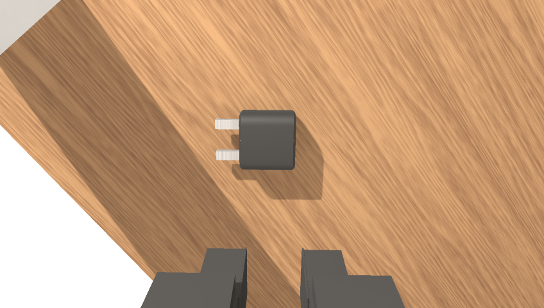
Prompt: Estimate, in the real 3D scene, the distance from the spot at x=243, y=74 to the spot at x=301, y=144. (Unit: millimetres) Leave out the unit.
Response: 63

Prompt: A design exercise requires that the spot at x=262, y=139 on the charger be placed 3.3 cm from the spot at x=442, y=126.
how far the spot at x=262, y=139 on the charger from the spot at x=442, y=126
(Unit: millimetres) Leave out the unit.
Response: 128

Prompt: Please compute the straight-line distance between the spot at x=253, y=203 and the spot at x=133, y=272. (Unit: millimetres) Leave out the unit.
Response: 113

